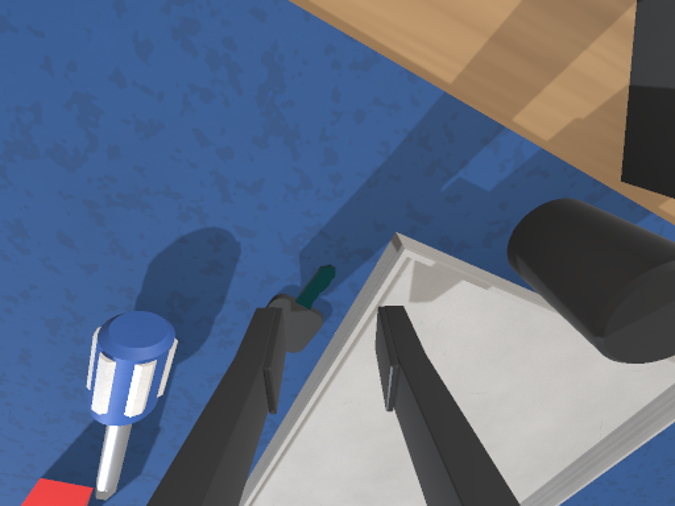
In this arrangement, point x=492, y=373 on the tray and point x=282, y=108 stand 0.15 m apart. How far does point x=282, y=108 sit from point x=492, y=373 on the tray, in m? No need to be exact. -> 0.15
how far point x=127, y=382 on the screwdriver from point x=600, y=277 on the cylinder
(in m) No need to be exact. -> 0.15
